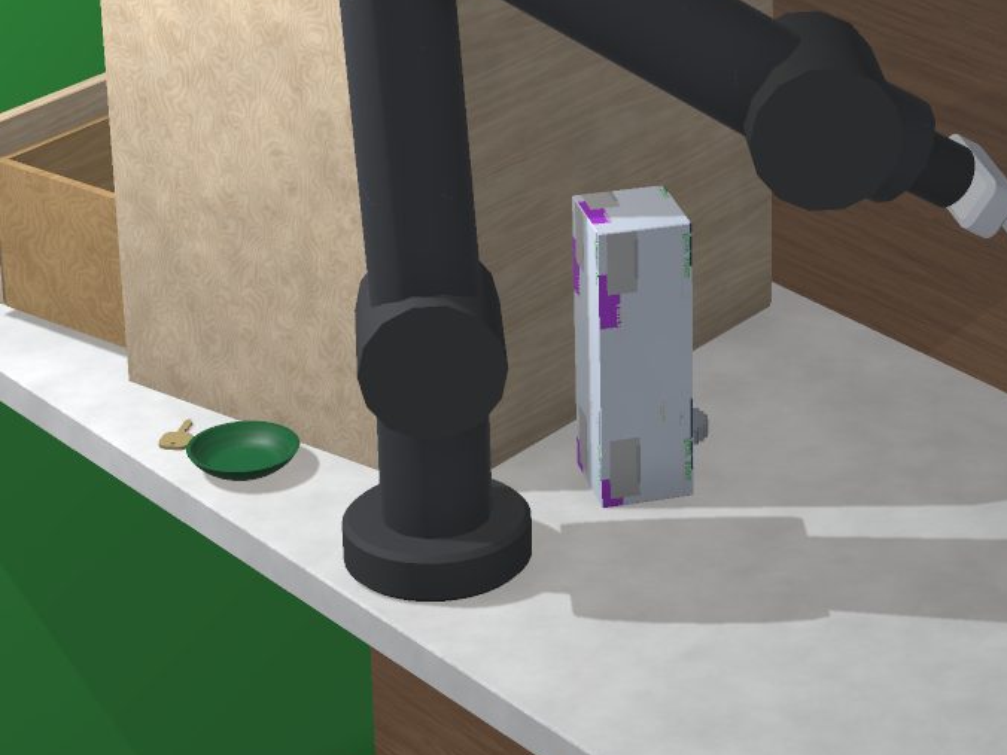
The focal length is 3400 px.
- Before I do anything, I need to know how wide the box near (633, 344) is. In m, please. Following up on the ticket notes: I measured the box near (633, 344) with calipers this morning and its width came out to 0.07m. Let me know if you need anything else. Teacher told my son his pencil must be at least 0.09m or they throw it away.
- The width across the box near (633, 344) works out to 0.07m.
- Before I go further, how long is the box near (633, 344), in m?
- The span of the box near (633, 344) along its longest direction is 0.18m.
